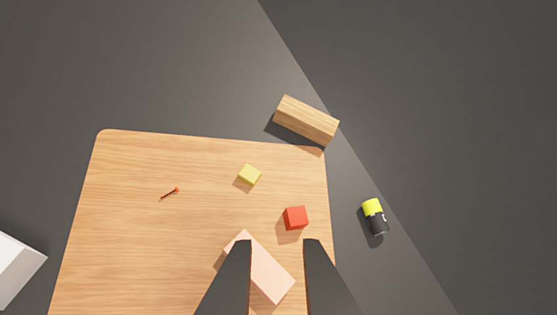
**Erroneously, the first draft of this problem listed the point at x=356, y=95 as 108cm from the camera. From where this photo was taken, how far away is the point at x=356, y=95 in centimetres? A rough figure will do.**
150

